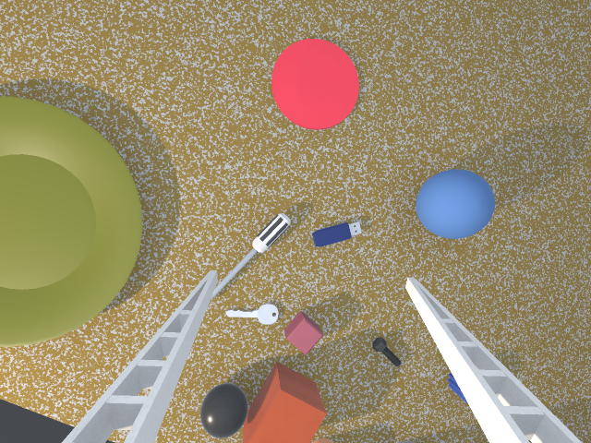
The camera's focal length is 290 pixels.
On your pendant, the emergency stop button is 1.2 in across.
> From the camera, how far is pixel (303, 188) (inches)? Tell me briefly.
11.7 in.
